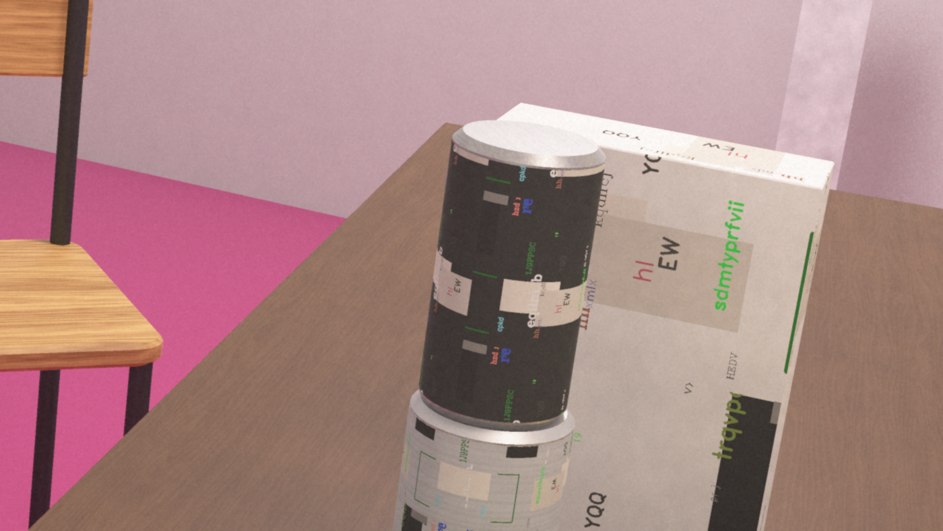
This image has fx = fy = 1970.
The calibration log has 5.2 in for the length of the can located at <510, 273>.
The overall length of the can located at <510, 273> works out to 5.2 in.
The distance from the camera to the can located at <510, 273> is 32 in.
